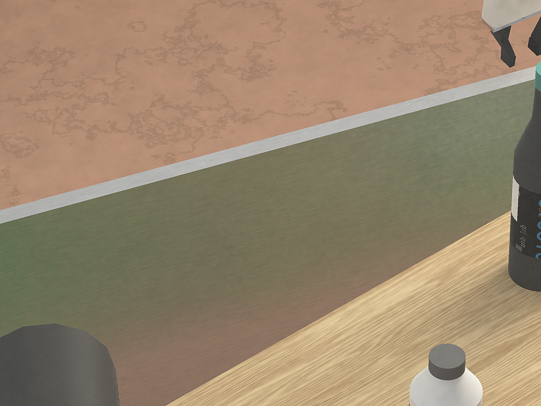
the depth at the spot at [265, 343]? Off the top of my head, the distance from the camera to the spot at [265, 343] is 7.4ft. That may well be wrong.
That's 8ft.
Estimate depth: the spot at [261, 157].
Roughly 7.4ft from the viewpoint.
